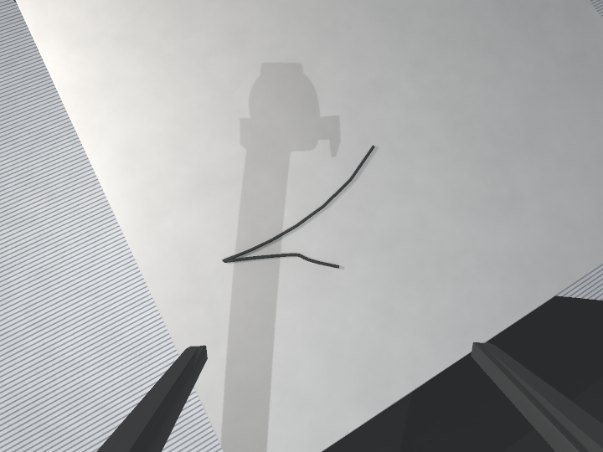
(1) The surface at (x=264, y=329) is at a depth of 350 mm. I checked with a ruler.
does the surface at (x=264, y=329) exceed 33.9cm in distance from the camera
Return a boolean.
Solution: True
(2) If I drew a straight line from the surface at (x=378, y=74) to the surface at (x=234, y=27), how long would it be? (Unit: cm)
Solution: 24cm
